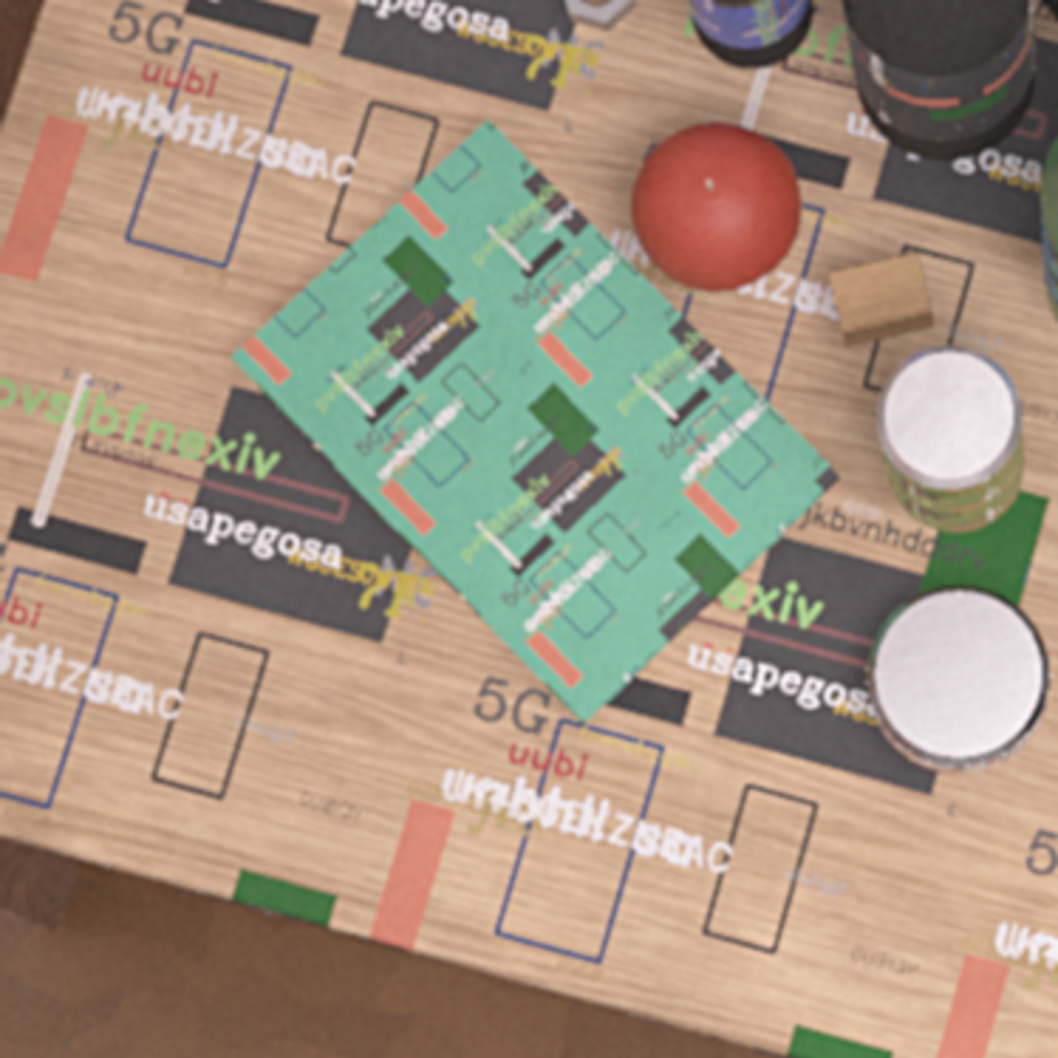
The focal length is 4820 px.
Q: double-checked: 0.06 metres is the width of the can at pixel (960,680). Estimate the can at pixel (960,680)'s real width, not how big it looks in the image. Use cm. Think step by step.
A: Physical size ≈ 6.0 cm (your figure)
Answer: 6.0 cm
